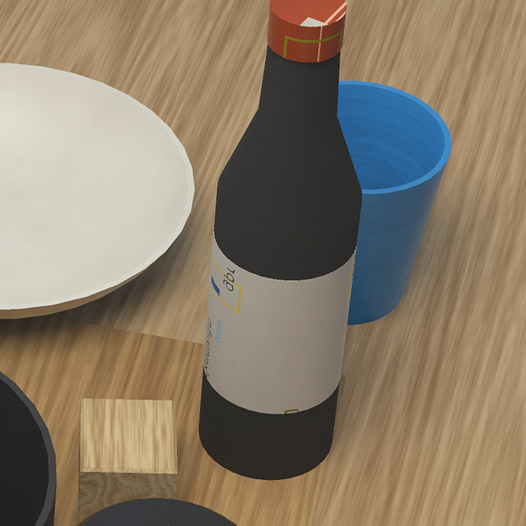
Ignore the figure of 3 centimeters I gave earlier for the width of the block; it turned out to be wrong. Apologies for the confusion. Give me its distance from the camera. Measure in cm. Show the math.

True span ≈ 4.1 cm
Opposite edges: (79, 461), (176, 461)
Span in the image = 176 − 79 = 97 px
Focal length ≈ 2610 px
Distance = focal length × true span / span in the image = 2610 × 4.1 / 97 = 110.3 cm
